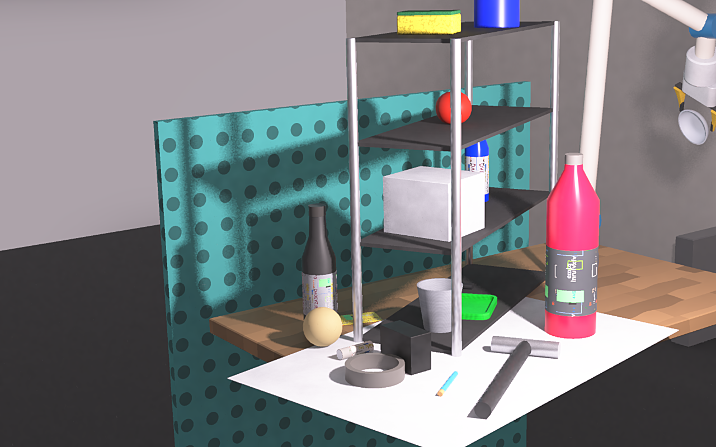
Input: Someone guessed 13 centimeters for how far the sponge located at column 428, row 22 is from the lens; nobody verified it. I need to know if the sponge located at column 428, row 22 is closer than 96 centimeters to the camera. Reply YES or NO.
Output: NO
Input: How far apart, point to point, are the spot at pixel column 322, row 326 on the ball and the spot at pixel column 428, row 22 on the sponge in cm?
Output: 53 centimeters
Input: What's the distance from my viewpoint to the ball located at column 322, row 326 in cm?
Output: 181 centimeters
